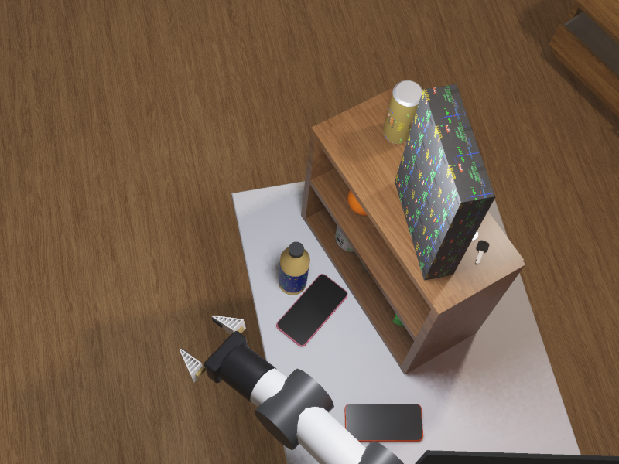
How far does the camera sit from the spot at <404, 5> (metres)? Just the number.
3.17
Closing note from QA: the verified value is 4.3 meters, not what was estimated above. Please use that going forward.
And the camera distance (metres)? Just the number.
4.3
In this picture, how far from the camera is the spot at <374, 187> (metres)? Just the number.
2.18
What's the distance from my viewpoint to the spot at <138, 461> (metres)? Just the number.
3.34
